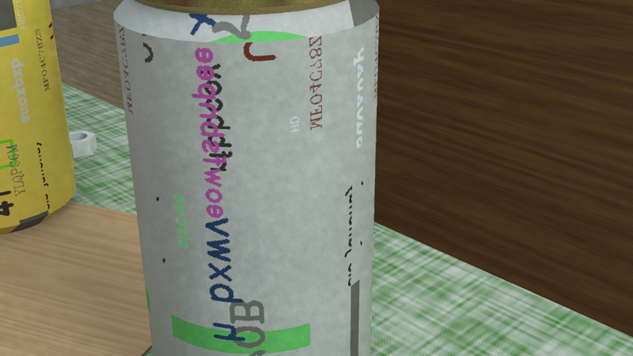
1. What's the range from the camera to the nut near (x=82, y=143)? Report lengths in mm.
roughly 411 millimeters
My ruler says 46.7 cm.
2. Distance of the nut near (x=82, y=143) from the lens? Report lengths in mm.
467 millimeters
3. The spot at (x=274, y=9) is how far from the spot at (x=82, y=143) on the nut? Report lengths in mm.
roughly 293 millimeters
